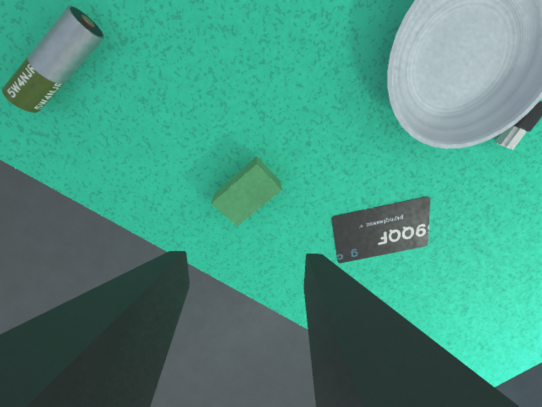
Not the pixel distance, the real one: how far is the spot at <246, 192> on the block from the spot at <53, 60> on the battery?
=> ~142 mm
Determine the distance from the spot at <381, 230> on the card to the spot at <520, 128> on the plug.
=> It comes to 124 mm.
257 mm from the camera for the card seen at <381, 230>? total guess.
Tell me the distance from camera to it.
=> I'd estimate 251 mm.
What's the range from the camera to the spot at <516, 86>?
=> About 188 mm.
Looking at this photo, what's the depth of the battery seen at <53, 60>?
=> Roughly 163 mm.
